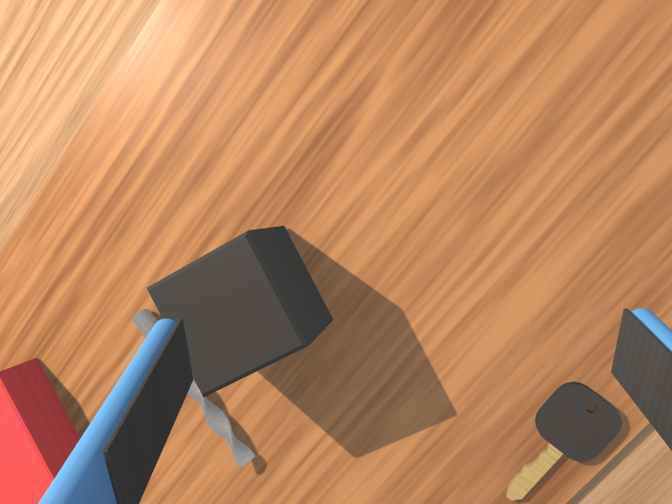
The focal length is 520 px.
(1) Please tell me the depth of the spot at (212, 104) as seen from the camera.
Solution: 0.205 meters
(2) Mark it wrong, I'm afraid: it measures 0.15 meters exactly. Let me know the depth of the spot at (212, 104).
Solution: 0.15 meters
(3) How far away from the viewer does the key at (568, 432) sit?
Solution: 0.136 meters
